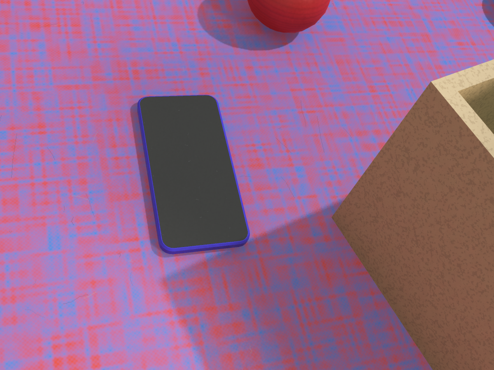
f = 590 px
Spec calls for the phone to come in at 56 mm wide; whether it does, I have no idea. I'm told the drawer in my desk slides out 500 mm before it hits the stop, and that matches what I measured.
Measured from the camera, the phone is 465 mm away.
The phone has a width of 70 mm.
